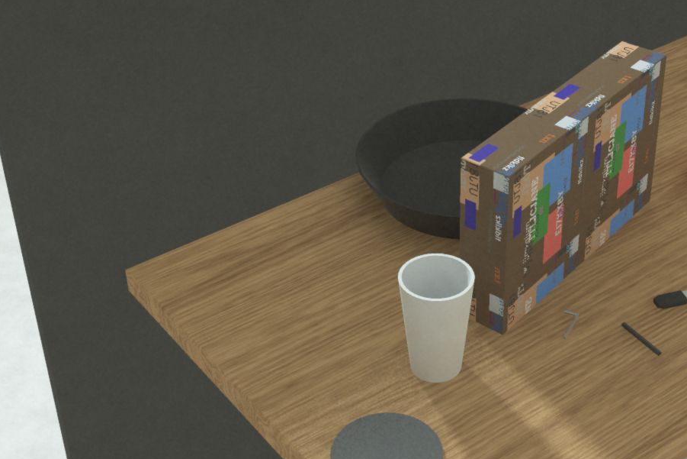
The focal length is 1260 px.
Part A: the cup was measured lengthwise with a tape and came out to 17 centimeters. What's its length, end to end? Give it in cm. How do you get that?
True size ≈ 17.0 cm (from the question)
So the length is 17.0 cm.
